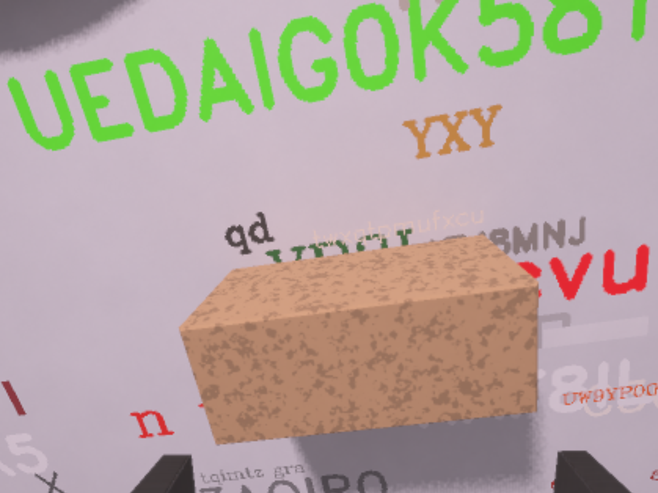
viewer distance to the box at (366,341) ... 12 centimetres
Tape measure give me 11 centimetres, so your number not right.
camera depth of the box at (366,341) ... 11 centimetres
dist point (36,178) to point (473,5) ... 16 centimetres
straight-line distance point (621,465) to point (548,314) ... 8 centimetres
